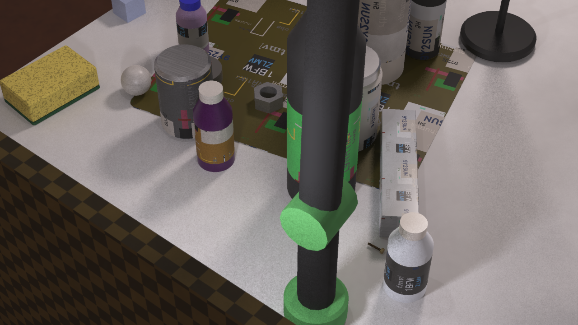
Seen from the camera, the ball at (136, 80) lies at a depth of 1.28 m.
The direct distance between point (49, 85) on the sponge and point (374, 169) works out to 0.46 m.
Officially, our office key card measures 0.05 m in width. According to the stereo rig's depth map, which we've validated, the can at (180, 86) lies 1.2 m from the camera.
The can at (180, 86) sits 1.2 m from the camera.
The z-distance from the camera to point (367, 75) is 1.17 m.
